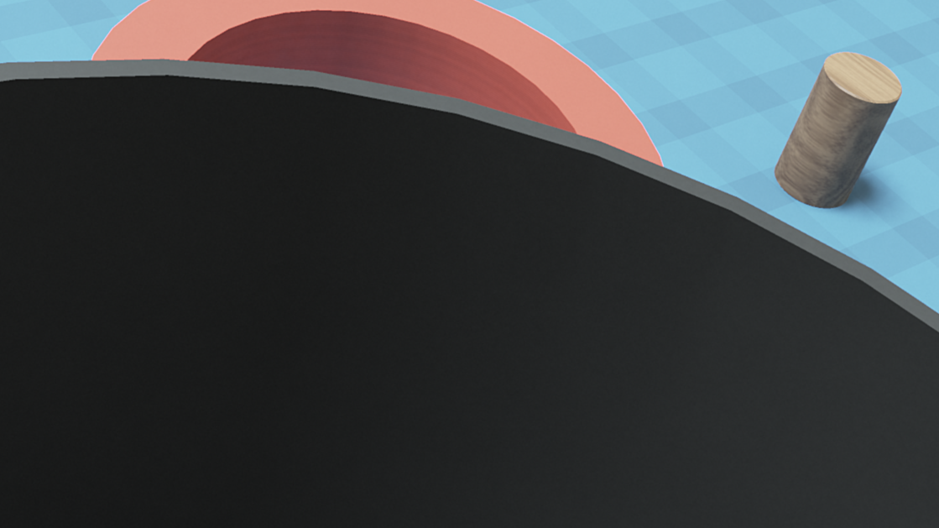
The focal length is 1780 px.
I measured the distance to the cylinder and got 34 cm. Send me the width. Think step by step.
Depth: about 34.0 cm (given)
Edge pixels: (801, 112), (873, 148)
Apparent size = sqrt((873 - 801)^2 + (148 - 112)^2) = 80 px
Real size = depth * apparent size / focal length = 34.0 * 80 / 1780 = 1.5 cm
